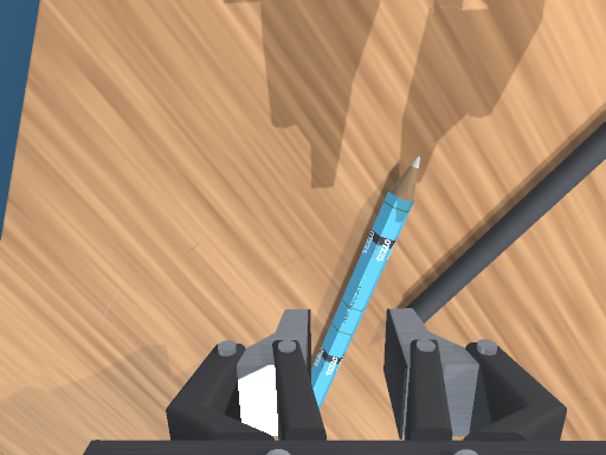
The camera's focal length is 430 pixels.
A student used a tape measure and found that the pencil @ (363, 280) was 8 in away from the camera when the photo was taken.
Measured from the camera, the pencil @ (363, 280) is 8 in away.
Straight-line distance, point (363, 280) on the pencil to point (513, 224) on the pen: 3 in.
